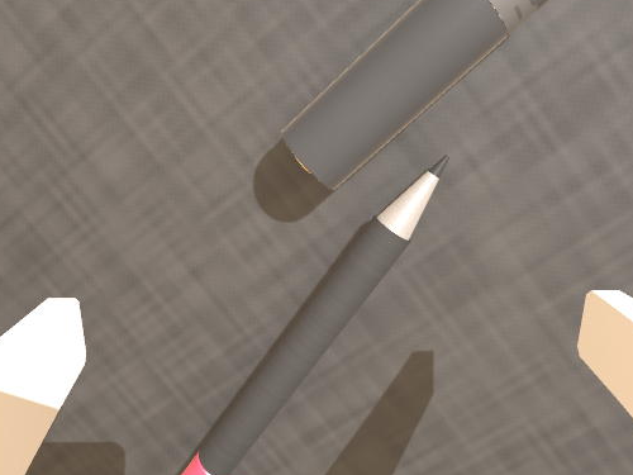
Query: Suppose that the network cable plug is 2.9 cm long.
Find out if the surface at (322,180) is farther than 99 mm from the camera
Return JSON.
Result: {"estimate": true}
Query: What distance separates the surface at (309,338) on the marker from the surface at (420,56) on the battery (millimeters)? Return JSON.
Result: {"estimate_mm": 81}
